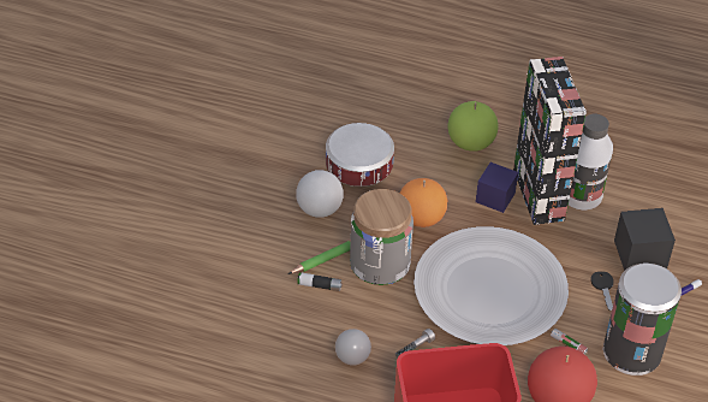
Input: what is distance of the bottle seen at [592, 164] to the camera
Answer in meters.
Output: 1.65 m
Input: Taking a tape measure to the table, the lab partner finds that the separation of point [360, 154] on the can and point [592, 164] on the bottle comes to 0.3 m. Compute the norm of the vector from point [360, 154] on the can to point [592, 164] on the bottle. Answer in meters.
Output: 0.3 m
